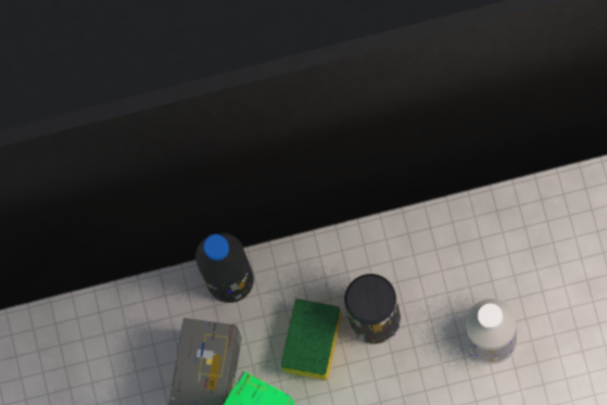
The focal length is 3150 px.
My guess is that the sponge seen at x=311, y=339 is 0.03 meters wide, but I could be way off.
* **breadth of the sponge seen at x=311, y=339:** 0.06 meters
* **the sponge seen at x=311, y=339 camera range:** 4.05 meters
